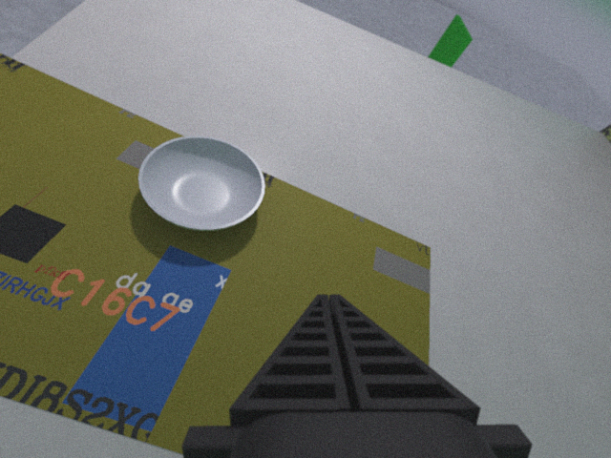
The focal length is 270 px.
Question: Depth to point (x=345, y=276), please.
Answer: 30.9 centimeters

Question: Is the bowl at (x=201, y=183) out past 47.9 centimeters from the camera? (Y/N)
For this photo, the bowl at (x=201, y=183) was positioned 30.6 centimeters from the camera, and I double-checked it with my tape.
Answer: N

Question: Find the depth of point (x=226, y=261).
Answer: 27.4 centimeters

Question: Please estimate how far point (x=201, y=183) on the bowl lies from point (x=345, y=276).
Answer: 19.4 centimeters

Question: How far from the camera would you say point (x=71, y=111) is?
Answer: 30.4 centimeters

